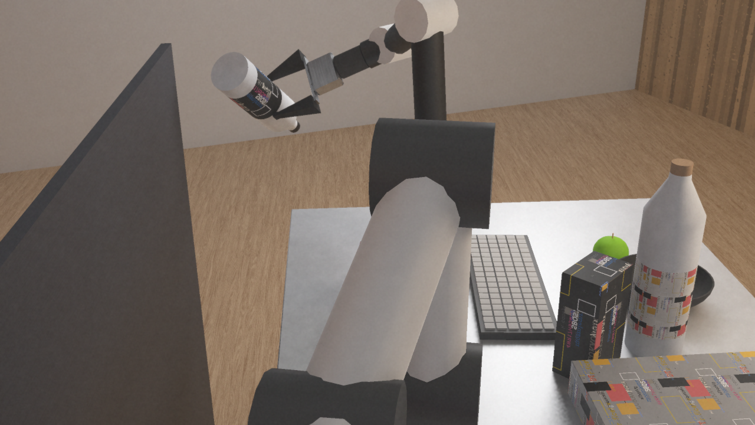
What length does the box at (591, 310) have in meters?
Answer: about 0.16 m
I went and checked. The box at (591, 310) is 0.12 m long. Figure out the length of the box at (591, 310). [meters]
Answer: 0.12 m
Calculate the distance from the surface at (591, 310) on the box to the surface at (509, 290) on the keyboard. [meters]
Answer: about 0.22 m
